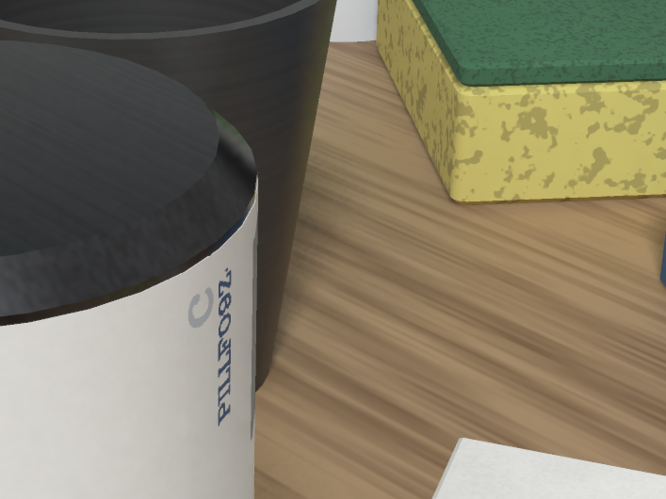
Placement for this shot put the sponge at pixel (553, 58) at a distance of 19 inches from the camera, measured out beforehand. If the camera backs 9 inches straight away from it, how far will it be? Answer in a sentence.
It works out to 28 inches.
